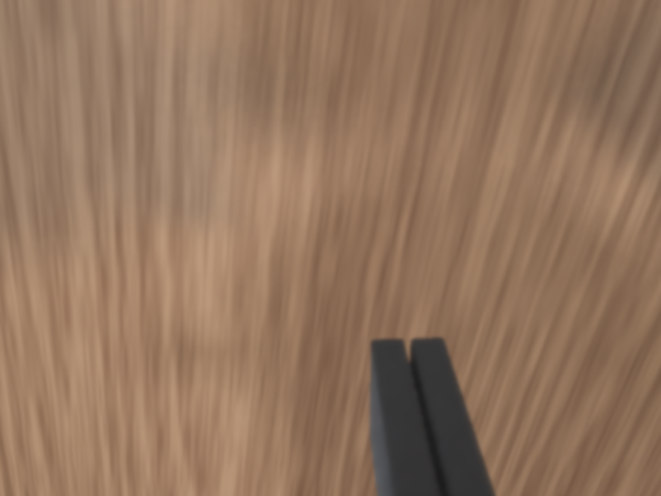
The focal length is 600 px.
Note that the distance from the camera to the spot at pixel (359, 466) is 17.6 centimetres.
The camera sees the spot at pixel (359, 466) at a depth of 17.6 centimetres.
